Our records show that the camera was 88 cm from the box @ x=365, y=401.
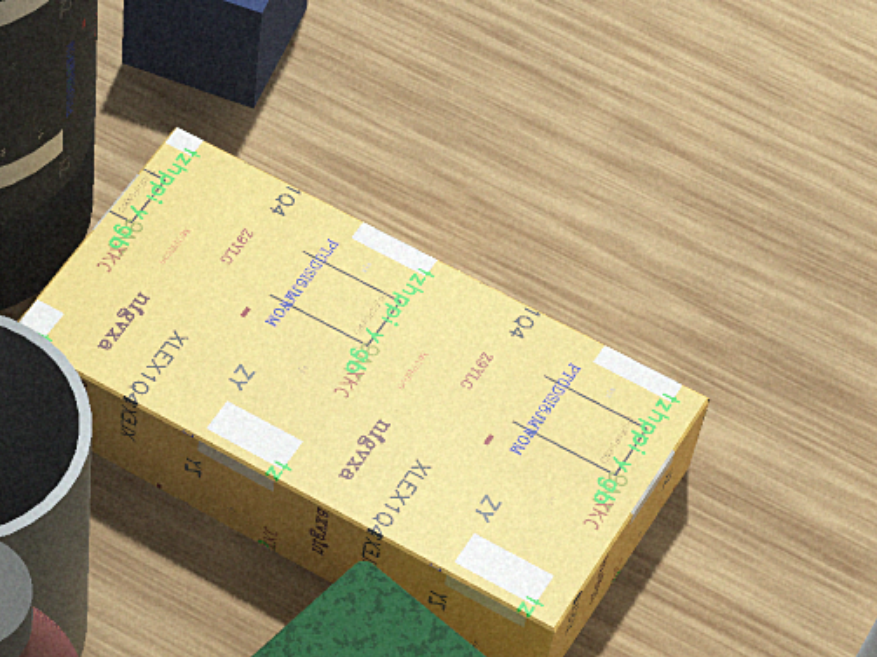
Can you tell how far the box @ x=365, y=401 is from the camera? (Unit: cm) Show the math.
Distance: about 88.0 cm (given)
No estimate is needed, so the answer is 88.0 cm.
